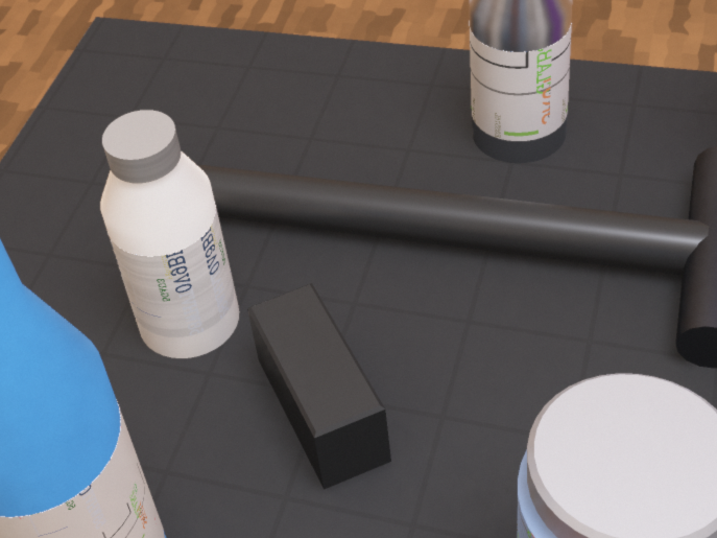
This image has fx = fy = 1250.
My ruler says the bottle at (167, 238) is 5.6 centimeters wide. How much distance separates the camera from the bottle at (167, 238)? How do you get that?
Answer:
True size: about 5.6 cm (as stated)
Endpoints: (113, 249), (217, 218)
Size in the image = sqrt((217 - 113)^2 + (249 - 218)^2) = 109 px
Depth = focal length * true size / size in the image = 1250 * 5.6 / 109 = 64.2 cm
